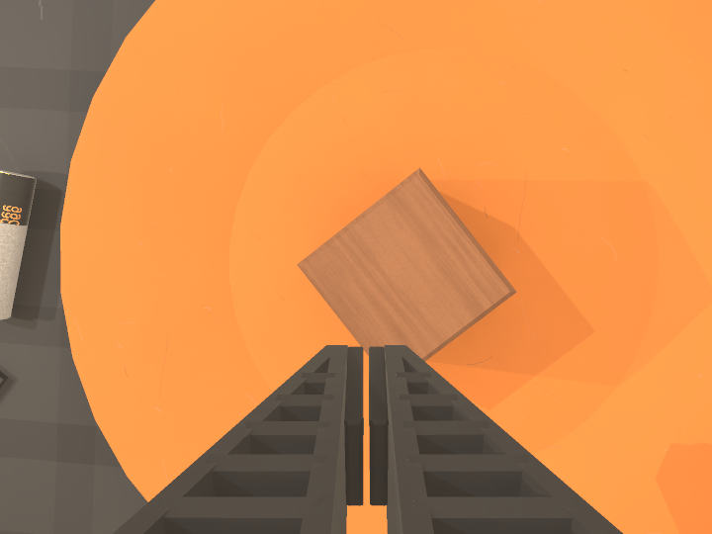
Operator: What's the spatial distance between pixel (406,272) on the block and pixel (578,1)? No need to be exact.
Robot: 11 cm.
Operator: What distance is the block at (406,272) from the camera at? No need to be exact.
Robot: 17 cm.
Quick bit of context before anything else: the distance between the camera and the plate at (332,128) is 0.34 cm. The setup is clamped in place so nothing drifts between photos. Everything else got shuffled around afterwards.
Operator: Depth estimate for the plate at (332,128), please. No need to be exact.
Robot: That 0.34 cm doesn't fit this picture. I'd estimate 21 cm.
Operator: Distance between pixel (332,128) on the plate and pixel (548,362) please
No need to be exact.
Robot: 11 cm.
